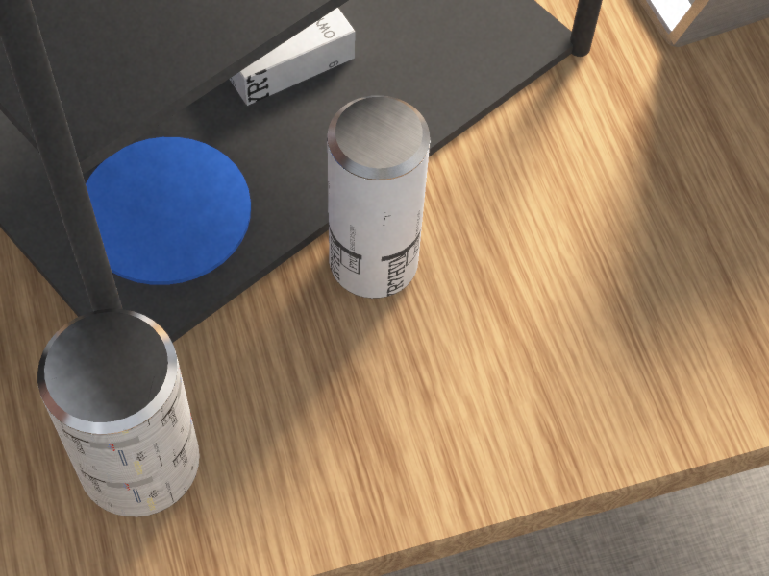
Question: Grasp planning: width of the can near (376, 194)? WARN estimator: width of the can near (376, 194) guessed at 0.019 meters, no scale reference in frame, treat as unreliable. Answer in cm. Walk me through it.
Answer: Depth ≈ 72.7 cm
Opposite edges: (328, 196), (424, 196)
Apparent size = 424 − 328 = 96 px
Focal length ≈ 1360 px
True size = depth × apparent size ÷ focal length = 72.7 × 96 ÷ 1360 = 5.1 cm
